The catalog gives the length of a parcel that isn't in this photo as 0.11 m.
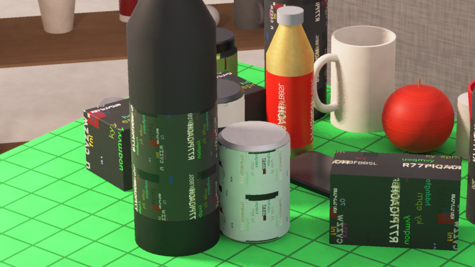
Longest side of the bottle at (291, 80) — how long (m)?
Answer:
Roughly 0.18 m at its longest.
